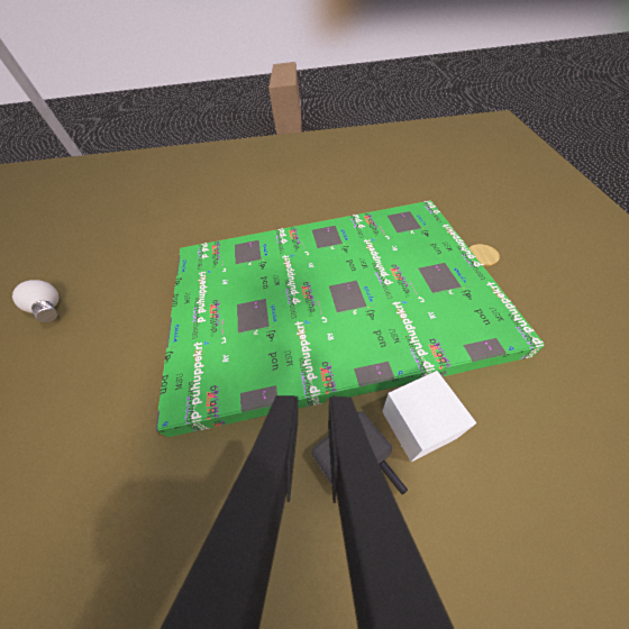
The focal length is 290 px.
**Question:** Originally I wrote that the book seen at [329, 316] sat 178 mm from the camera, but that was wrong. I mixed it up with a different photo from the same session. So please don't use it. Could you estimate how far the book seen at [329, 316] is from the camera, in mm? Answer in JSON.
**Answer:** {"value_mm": 208}

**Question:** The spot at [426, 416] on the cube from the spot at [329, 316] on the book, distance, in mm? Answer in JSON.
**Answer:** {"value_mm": 92}

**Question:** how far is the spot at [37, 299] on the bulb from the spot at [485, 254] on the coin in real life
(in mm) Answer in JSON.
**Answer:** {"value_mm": 377}

